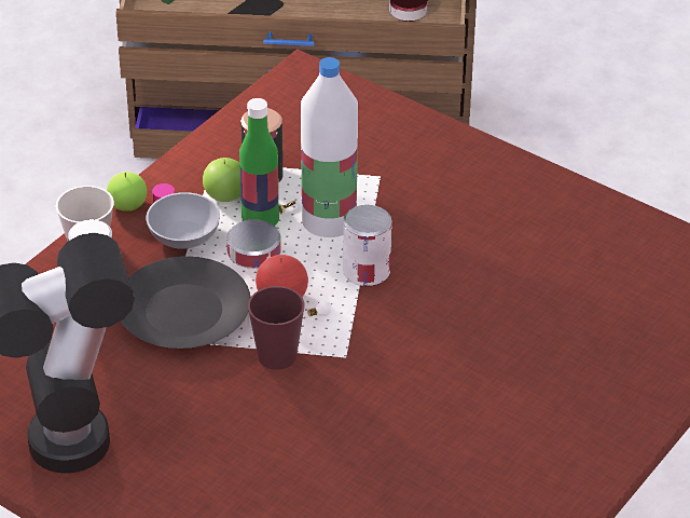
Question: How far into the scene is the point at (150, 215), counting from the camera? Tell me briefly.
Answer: Its depth is about 3.27 m.

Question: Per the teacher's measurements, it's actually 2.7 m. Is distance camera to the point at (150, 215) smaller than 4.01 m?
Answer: yes

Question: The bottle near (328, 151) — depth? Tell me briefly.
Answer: 2.61 m from the camera.

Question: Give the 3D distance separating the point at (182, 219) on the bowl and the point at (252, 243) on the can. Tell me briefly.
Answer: I get 0.12 m.

